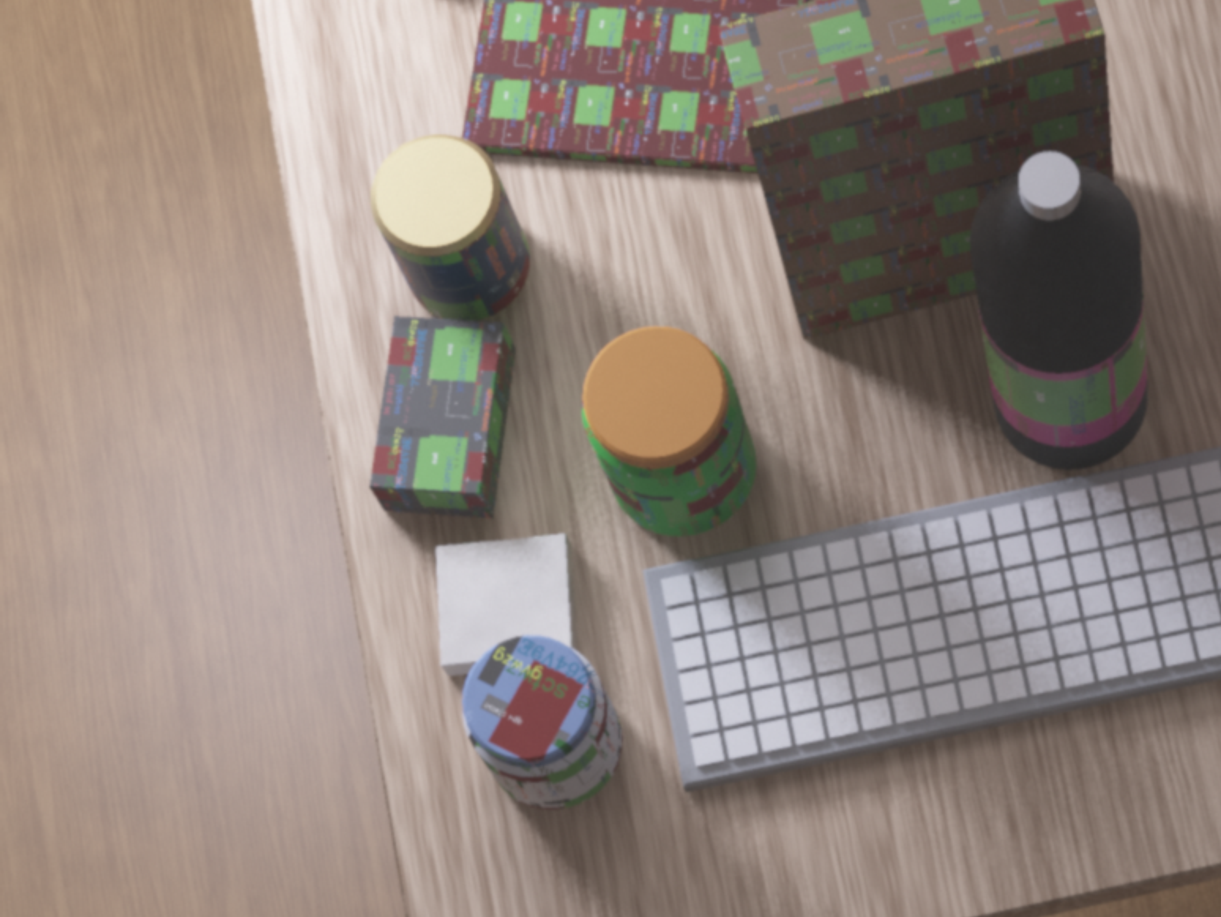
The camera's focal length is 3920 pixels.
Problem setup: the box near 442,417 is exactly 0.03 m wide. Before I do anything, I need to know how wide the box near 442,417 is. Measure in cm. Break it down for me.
Actual size = 3.0 cm (given)
There's nothing to calculate: the width is 3.0 cm.
